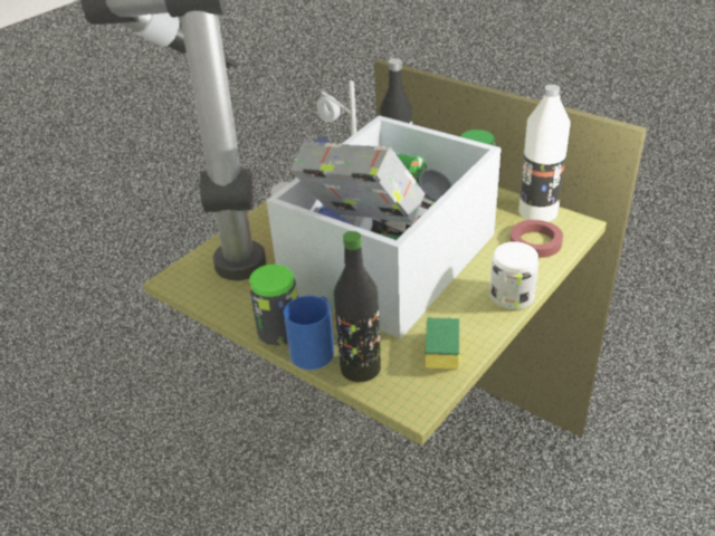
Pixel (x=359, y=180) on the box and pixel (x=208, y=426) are 134 centimetres apart.
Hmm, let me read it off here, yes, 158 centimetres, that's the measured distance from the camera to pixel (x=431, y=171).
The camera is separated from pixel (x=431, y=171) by 158 centimetres.
